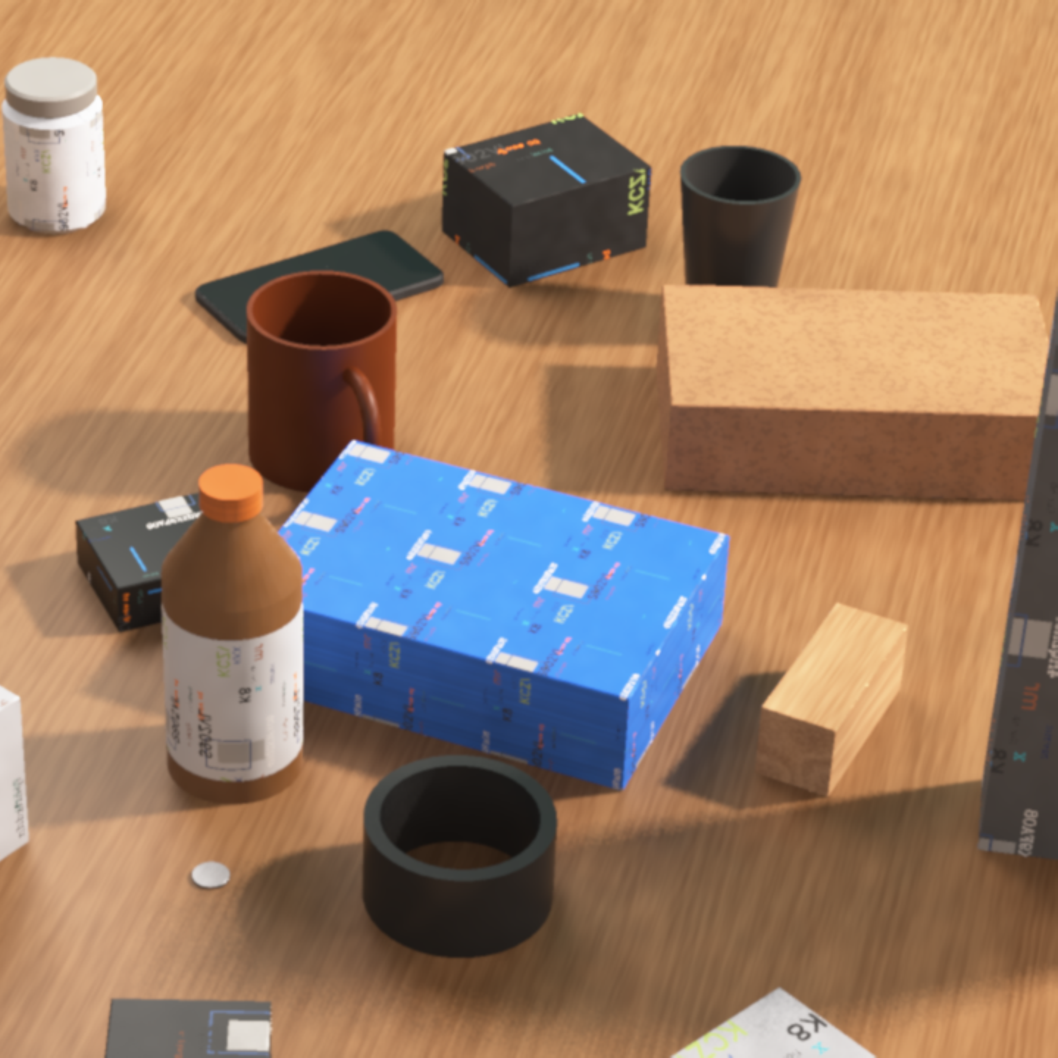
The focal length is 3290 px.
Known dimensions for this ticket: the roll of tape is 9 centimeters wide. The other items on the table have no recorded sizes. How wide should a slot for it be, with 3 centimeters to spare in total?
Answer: 12 centimeters
